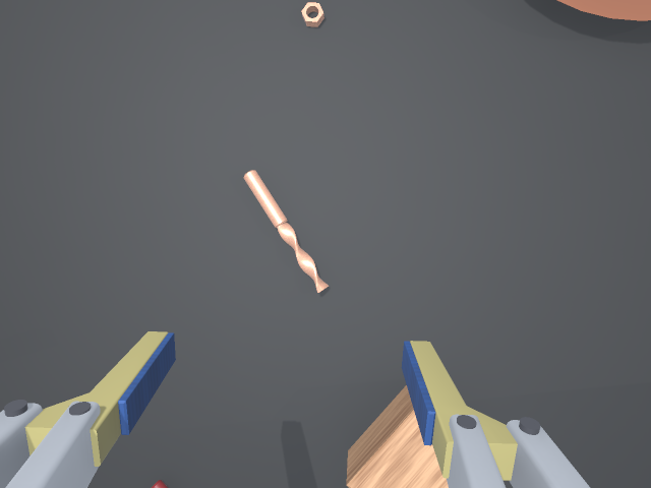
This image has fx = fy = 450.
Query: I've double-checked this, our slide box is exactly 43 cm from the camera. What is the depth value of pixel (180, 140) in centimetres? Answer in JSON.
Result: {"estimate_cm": 30.4}
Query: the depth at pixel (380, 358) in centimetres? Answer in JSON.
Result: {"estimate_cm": 28.8}
